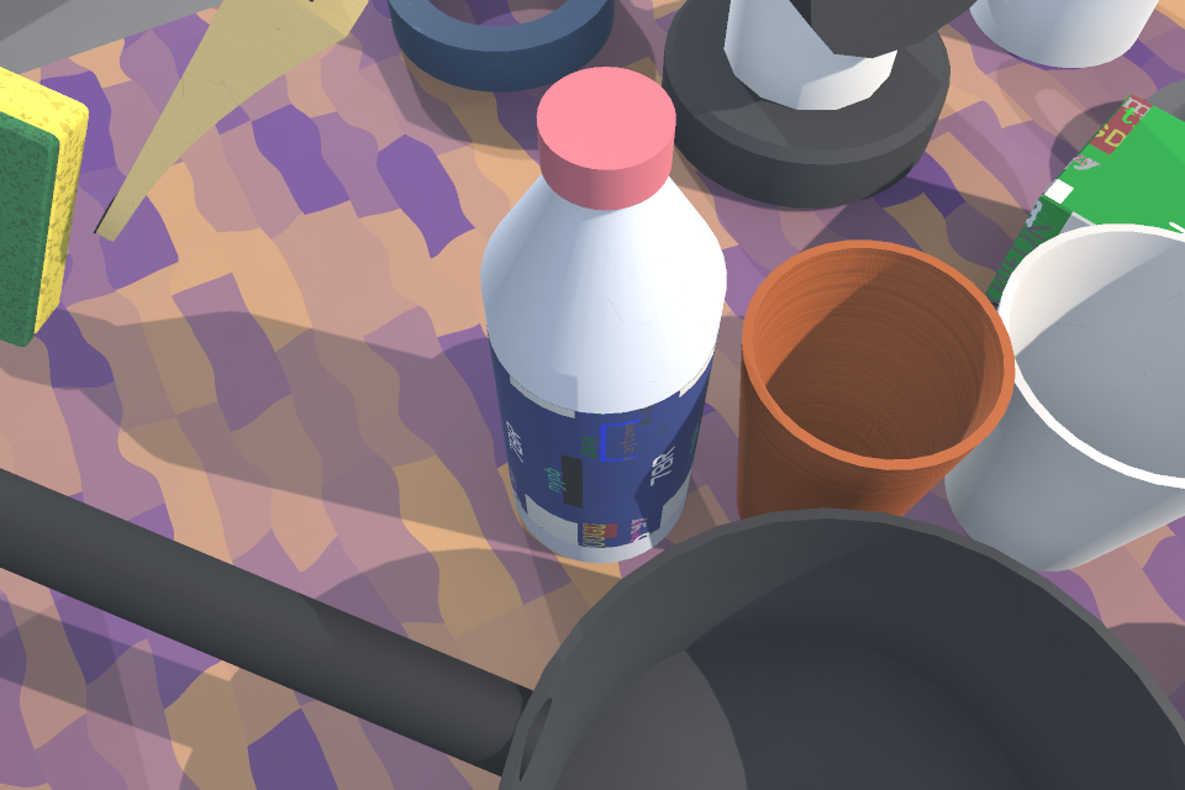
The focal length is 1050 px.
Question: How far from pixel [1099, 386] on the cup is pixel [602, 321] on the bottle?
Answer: around 8.4 inches

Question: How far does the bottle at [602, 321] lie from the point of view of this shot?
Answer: around 9.9 inches

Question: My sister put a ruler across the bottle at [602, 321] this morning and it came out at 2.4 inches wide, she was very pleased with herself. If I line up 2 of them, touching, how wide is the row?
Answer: 4.8 inches

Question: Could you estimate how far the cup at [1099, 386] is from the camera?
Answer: around 14.6 inches

